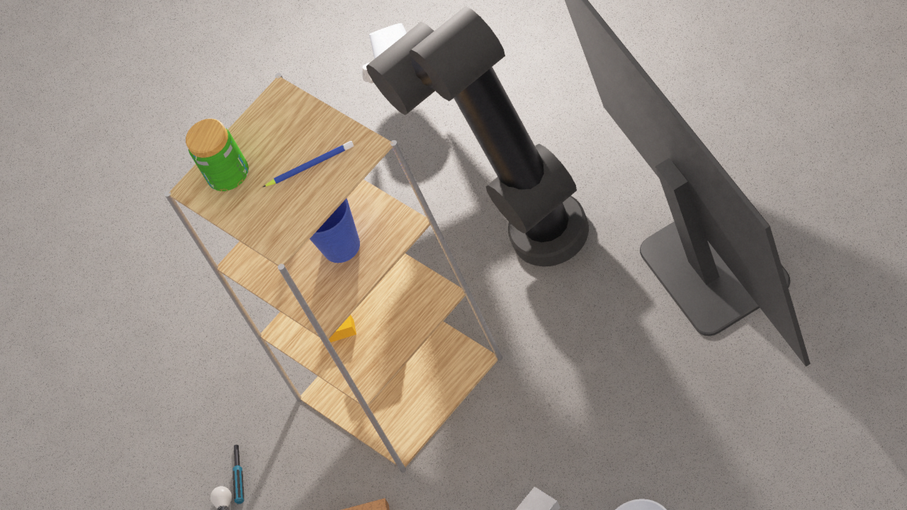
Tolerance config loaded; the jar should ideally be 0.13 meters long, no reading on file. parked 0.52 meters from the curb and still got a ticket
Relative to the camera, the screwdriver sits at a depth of 3.91 meters.
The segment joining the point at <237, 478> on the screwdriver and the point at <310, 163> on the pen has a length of 0.68 meters.
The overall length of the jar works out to 0.11 meters.
